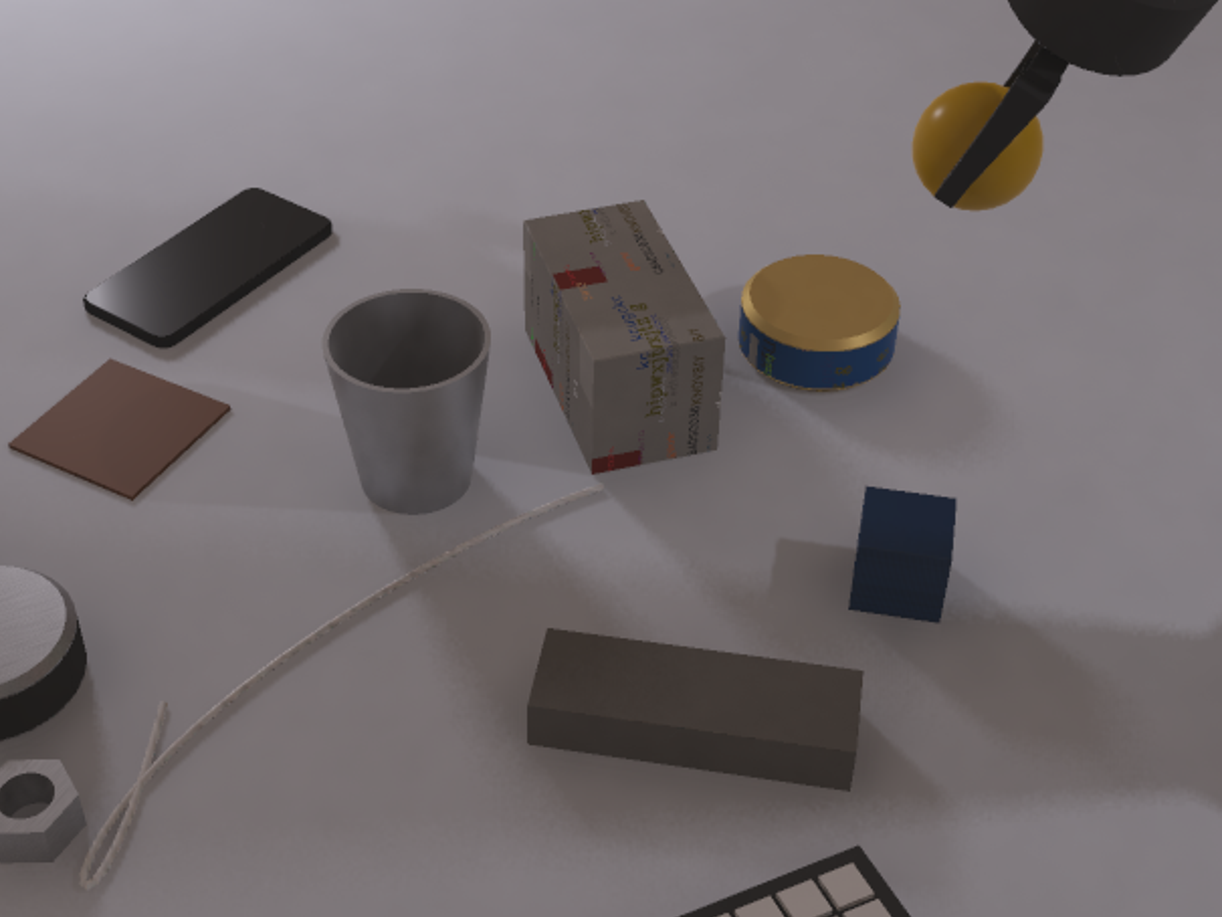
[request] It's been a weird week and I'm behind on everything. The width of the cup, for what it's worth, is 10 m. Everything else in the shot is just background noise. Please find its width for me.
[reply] It looks closer to 0.071 m, so I'd double-check that 10 m.
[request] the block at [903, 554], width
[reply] 0.042 m
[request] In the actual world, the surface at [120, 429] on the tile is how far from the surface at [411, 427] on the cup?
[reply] 0.187 m
